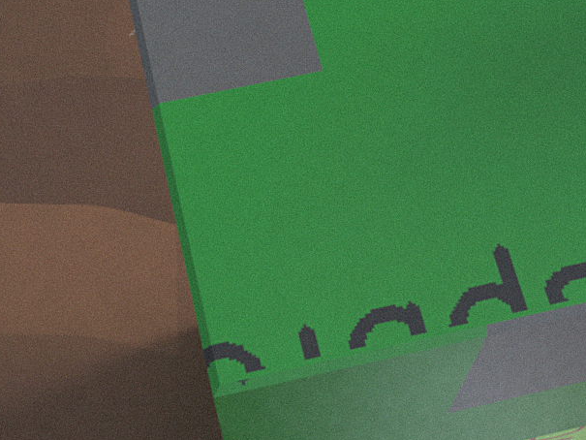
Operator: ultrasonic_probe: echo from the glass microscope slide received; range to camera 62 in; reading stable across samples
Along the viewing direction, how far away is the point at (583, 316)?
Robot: ~4.1 in
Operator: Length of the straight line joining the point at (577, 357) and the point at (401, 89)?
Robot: ~1.3 in
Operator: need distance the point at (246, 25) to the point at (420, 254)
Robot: ~1.2 in
